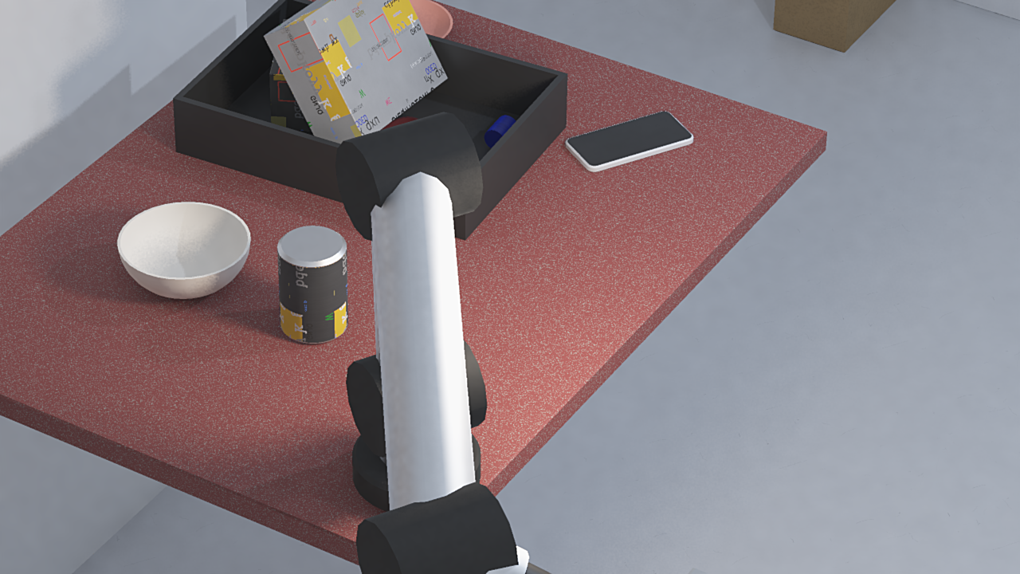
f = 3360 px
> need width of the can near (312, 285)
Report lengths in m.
roughly 0.07 metres
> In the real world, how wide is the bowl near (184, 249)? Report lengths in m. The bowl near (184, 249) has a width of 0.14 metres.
0.14 metres
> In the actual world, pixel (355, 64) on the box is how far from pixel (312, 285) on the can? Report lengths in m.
roughly 0.36 metres
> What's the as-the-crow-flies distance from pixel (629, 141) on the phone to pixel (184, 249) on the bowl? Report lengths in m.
roughly 0.54 metres
